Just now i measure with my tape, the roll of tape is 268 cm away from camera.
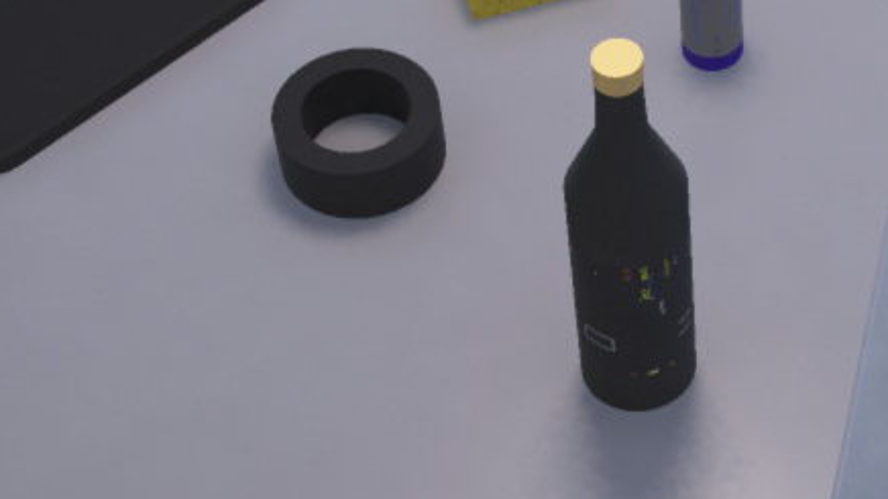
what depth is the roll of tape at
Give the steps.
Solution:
Depth: about 268.0 cm (as stated)
There's nothing to calculate: the depth is 268.0 cm.
